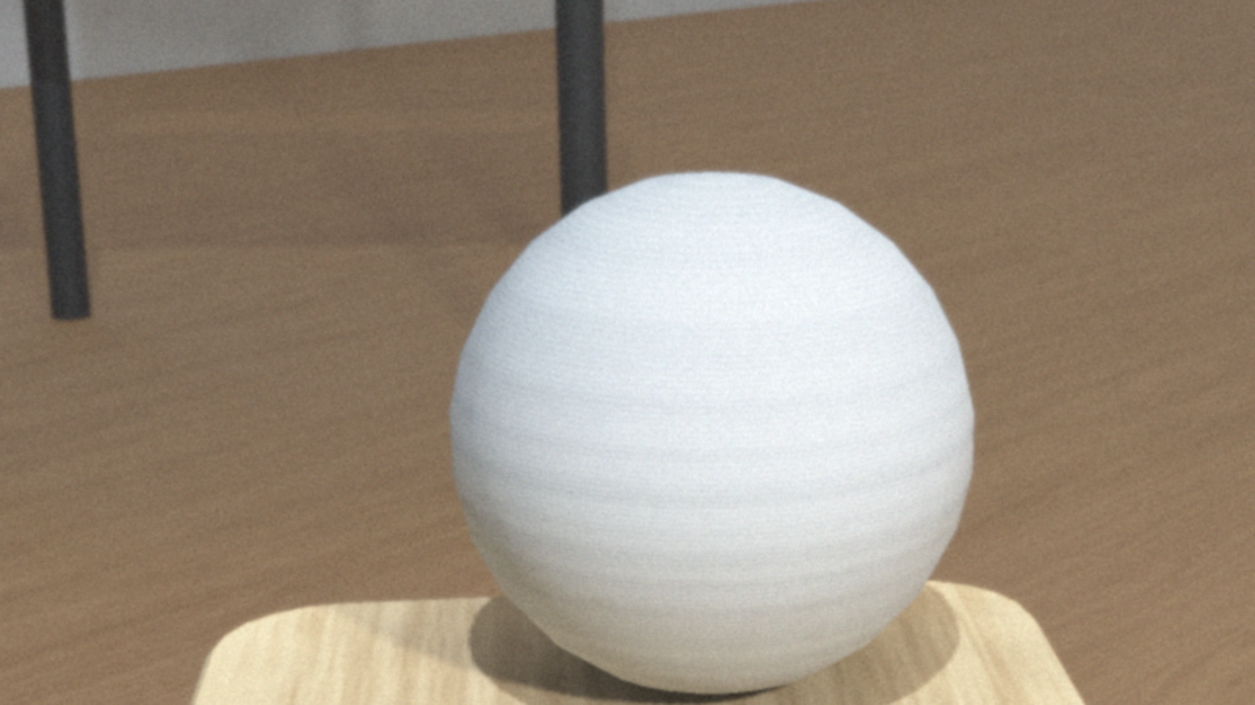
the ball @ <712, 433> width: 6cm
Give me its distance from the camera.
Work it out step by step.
Physical span = 6.0 cm (your figure)
Edge pixels: (452, 433), (972, 433)
Span in the image = 972 - 452 = 520 px
Focal length: about 2330 px
Distance from the camera = focal length * physical span / span in the image = 2330 * 6.0 / 520 = 26.9 cm
